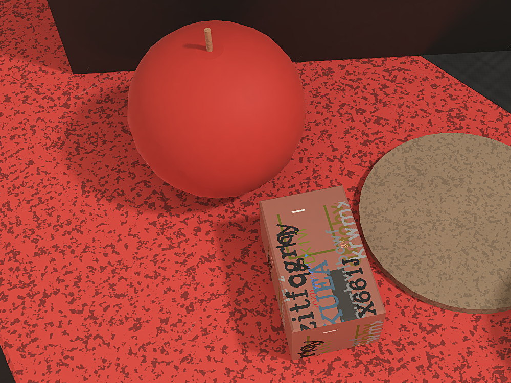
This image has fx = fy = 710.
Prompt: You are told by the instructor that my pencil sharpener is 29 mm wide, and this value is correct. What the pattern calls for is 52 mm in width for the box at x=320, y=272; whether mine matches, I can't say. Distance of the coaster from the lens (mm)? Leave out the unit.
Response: 312

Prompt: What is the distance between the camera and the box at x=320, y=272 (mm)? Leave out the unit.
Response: 272

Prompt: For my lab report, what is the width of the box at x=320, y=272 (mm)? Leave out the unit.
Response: 38

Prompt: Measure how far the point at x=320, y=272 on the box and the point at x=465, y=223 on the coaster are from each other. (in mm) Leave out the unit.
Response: 80

